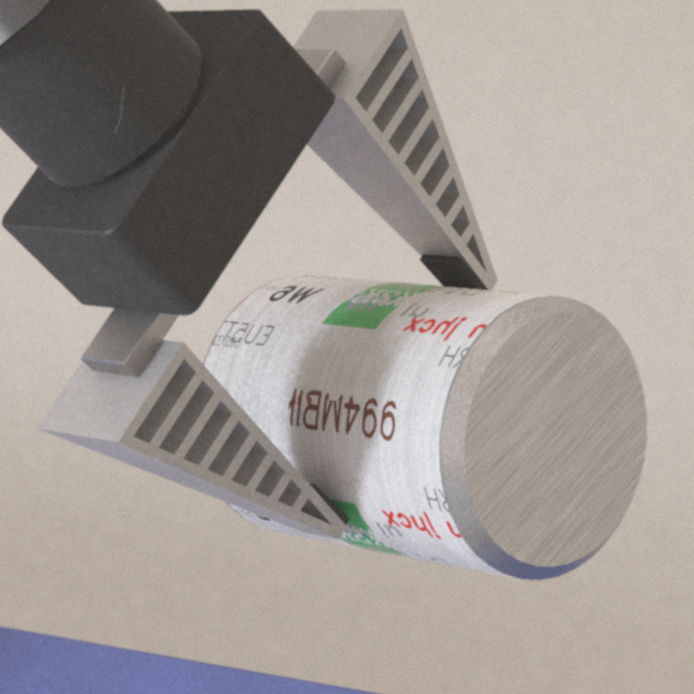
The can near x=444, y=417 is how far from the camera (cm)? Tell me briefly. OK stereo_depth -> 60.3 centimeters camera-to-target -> Using the given value, 60.3 centimeters.
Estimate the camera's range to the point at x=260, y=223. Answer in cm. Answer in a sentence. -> That's 187.9 centimeters.
